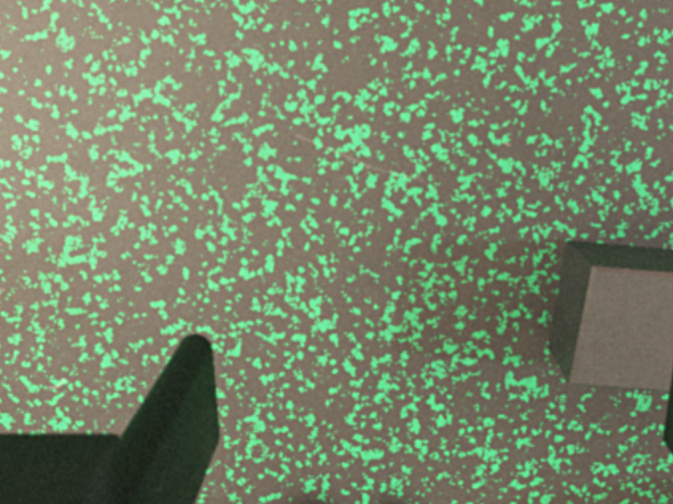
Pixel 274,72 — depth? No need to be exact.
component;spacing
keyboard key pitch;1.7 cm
around 15 cm
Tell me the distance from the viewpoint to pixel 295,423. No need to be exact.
around 18 cm
